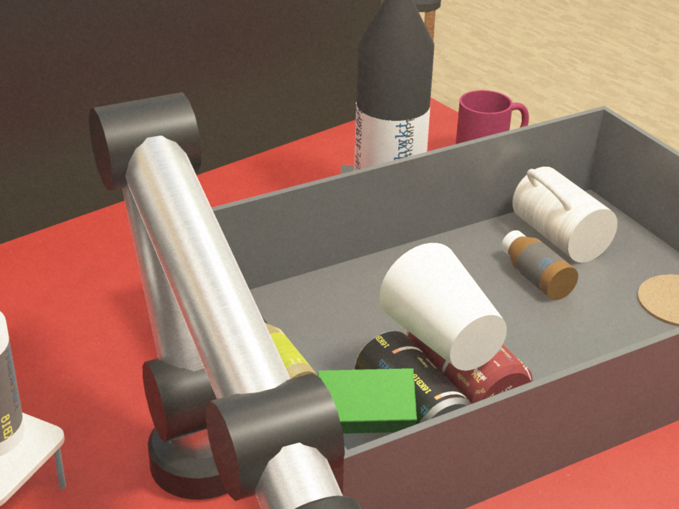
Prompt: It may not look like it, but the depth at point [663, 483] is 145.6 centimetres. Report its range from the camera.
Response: 145.6 centimetres.

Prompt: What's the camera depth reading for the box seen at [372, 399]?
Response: Approximately 140.8 centimetres.

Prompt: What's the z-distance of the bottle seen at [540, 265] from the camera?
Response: Approximately 175.7 centimetres.

